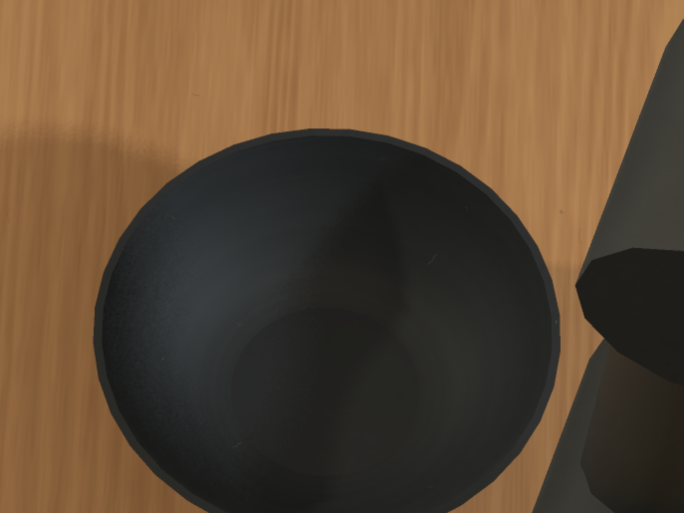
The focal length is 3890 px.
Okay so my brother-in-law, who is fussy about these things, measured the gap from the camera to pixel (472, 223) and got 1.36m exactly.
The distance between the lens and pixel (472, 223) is 1.36m.
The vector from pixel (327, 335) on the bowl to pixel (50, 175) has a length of 0.12m.
